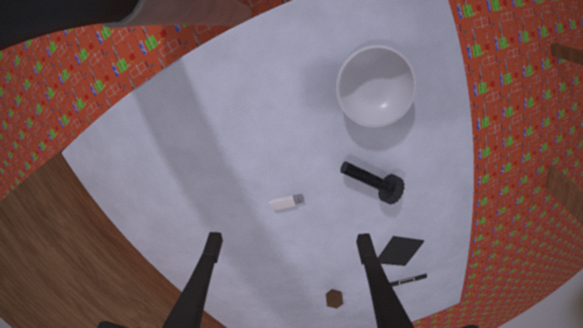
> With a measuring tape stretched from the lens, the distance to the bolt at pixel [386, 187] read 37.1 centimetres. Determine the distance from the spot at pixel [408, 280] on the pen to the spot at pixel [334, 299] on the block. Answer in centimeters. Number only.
18.7
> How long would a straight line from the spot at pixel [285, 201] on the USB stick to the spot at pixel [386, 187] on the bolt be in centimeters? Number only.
16.1
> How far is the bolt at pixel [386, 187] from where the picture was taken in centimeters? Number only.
37.1
